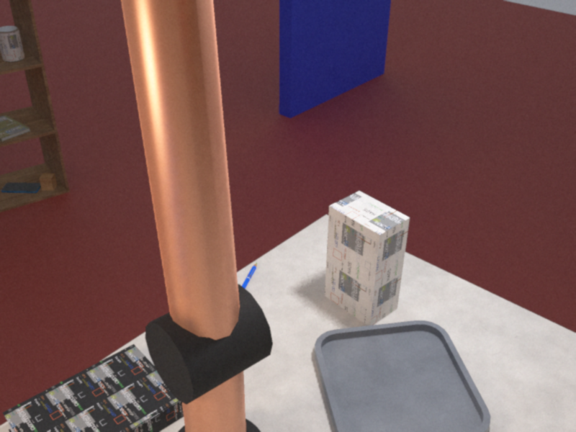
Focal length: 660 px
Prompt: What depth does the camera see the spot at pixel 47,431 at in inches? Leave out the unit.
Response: 29

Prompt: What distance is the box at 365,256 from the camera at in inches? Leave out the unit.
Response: 34.5

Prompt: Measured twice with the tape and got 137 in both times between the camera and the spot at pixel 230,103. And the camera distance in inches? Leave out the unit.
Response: 137

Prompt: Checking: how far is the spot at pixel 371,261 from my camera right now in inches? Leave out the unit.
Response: 35.4

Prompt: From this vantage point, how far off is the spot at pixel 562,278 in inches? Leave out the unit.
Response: 89.8

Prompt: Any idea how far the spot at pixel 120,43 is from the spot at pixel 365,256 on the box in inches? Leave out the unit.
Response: 146.7

